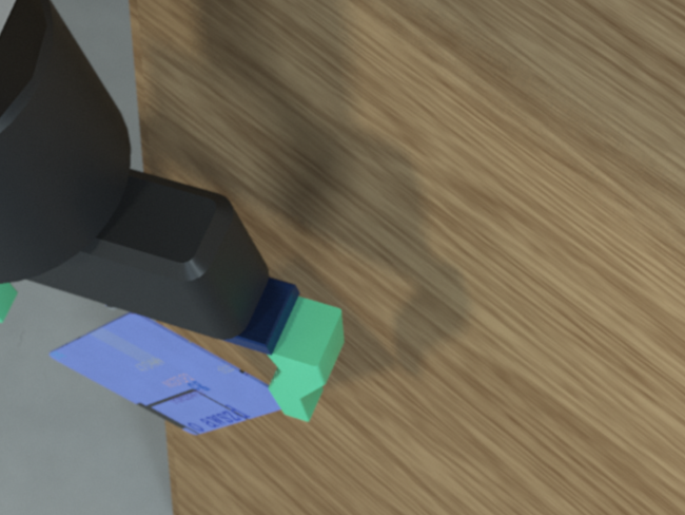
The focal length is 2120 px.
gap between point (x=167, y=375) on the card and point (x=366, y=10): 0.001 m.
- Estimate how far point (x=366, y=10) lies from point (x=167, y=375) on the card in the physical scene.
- I think there's been a mix-up: it looks like 0.141 m, not 0.001 m.
